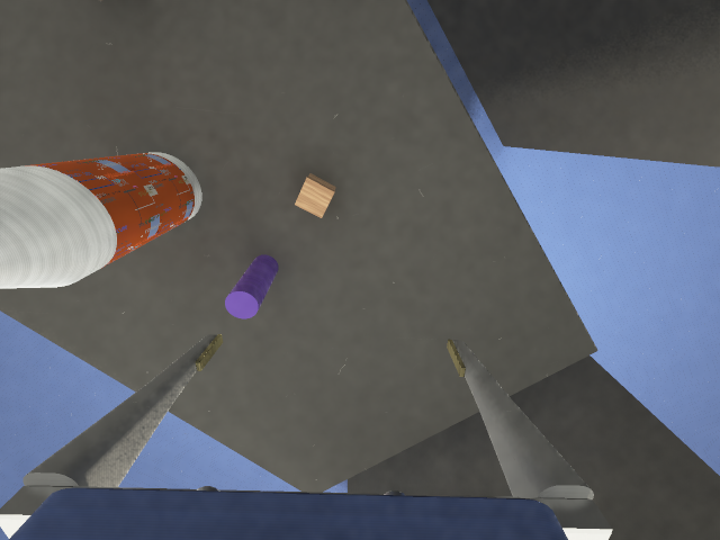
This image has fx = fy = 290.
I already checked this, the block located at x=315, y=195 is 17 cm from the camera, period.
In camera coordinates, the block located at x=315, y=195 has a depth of 17 cm.
